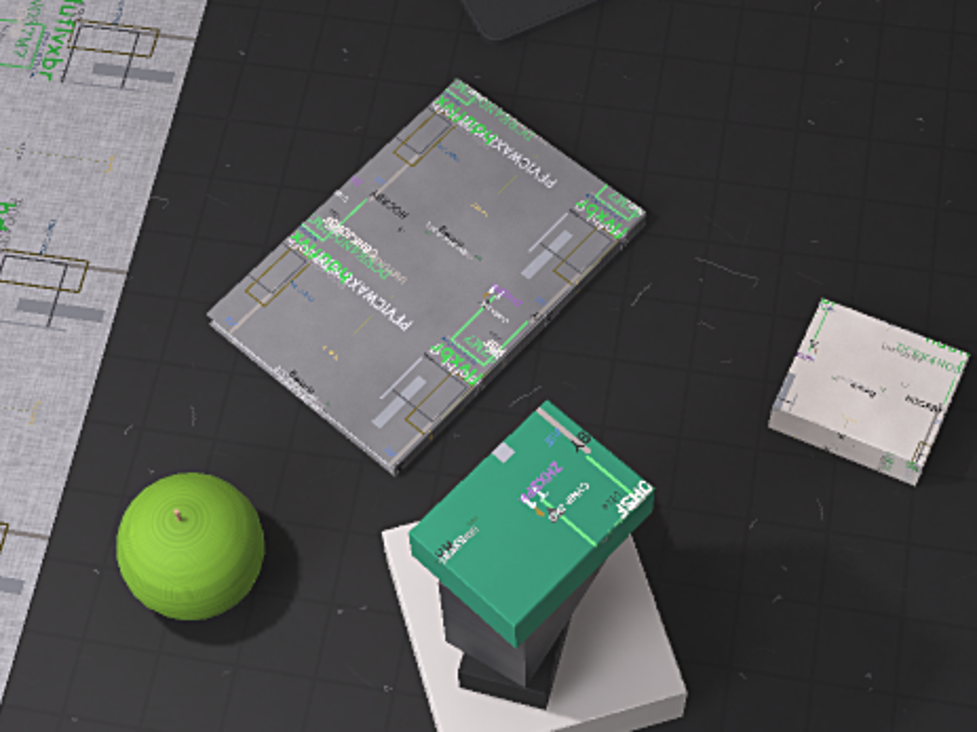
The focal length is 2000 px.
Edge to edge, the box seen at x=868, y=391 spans 83 mm.
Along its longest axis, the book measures 212 mm.
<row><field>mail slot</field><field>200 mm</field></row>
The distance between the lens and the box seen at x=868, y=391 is 1060 mm.
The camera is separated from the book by 1126 mm.
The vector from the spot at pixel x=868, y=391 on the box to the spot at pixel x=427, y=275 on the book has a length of 251 mm.
